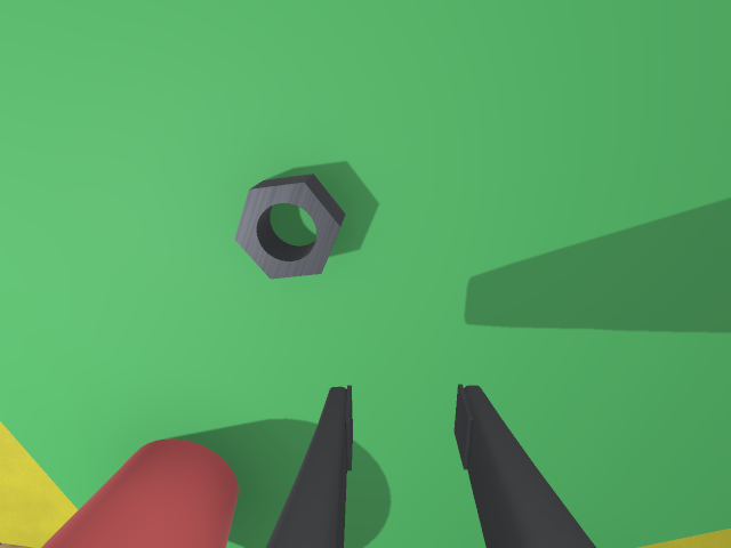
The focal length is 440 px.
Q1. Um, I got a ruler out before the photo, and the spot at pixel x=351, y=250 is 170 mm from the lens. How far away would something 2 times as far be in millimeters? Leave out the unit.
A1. 340

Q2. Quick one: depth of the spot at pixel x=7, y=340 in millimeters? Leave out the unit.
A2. 197

